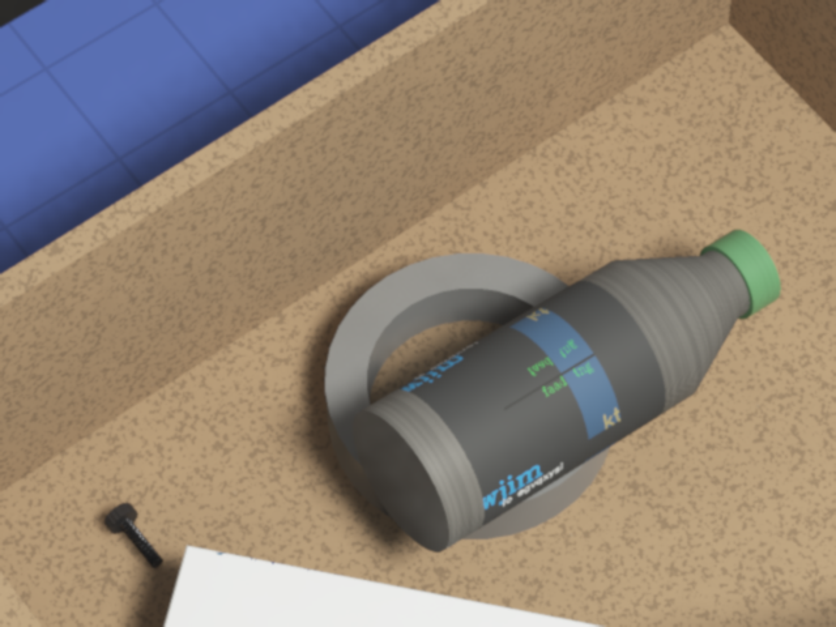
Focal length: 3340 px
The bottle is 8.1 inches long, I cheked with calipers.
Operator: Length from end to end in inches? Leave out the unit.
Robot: 8.1
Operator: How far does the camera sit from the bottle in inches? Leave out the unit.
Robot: 56.1
